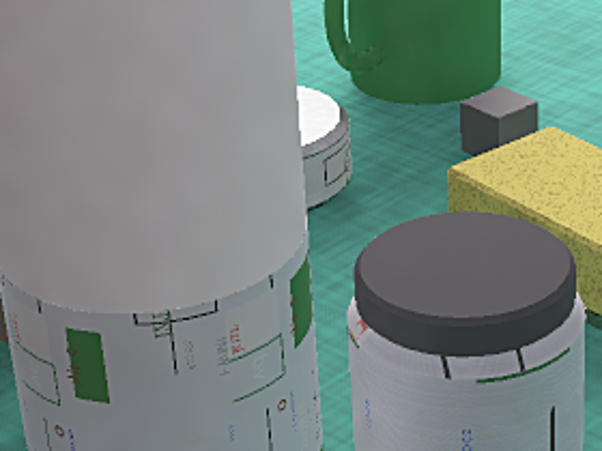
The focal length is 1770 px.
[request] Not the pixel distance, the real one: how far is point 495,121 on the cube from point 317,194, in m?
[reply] 0.095 metres
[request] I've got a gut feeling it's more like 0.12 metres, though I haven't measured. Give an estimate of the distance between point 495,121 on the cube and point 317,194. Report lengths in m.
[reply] 0.095 metres
